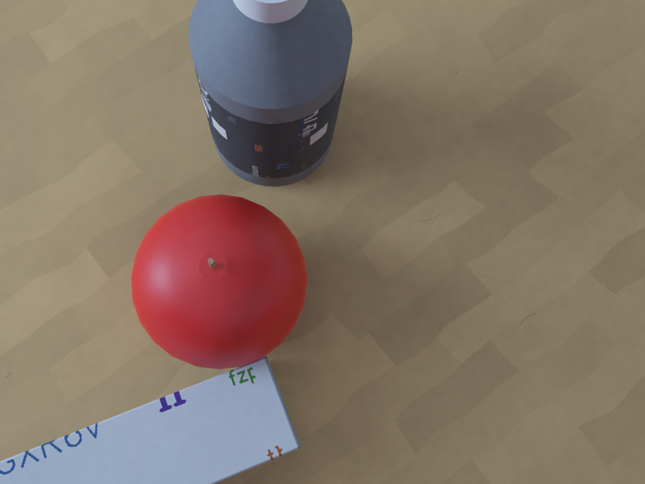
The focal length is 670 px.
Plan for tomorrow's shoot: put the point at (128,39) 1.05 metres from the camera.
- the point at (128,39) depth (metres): 0.39
